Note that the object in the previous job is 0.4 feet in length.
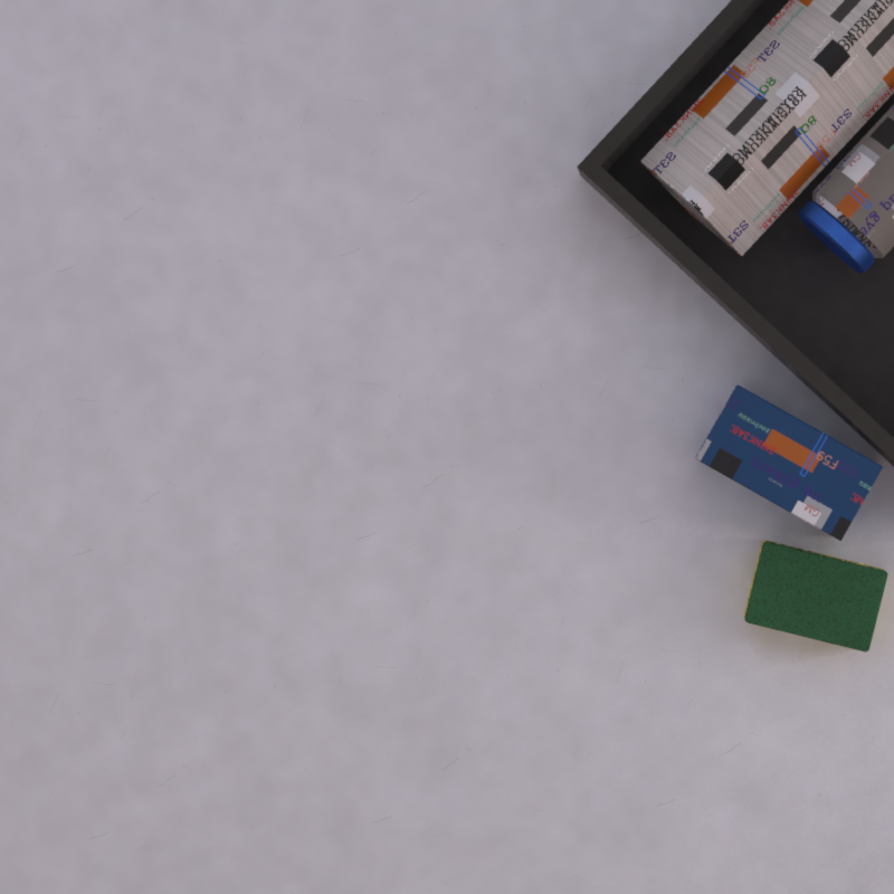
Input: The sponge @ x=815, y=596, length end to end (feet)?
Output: I'd say 0.3 feet.
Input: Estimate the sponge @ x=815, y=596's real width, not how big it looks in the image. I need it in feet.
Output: 0.2 feet or so.
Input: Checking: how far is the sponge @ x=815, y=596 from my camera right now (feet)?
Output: The camera is 6.9 feet from the sponge @ x=815, y=596.
